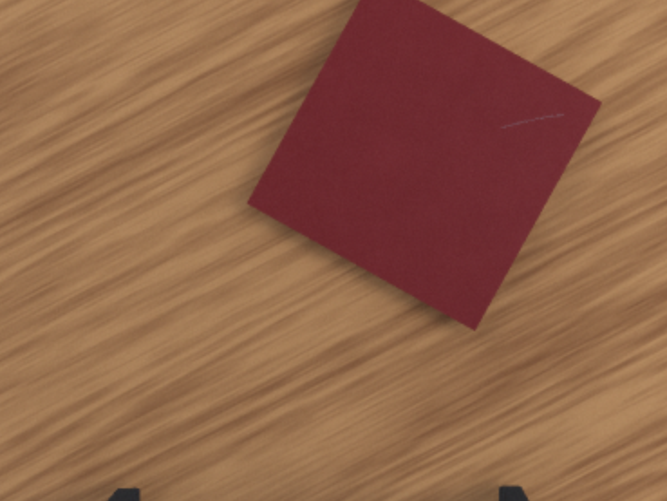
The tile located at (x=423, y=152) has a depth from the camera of 14.8 cm.
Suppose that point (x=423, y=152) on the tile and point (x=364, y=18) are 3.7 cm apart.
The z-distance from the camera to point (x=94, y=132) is 16 cm.
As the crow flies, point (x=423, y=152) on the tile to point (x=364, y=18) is 3.7 cm.
